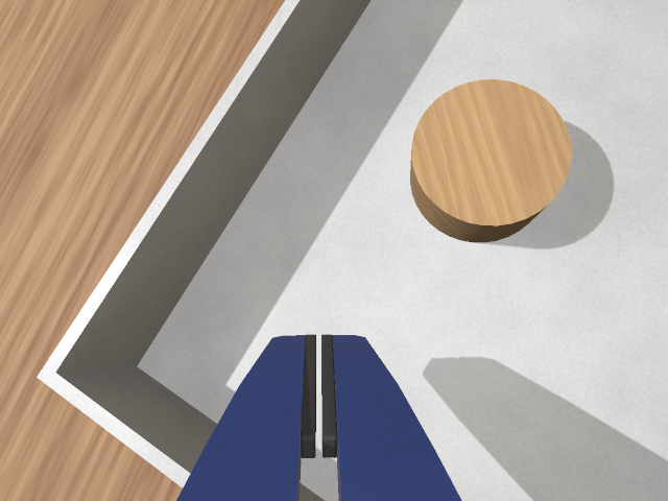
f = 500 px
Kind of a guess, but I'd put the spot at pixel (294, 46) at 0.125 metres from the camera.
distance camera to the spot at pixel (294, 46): 0.134 metres
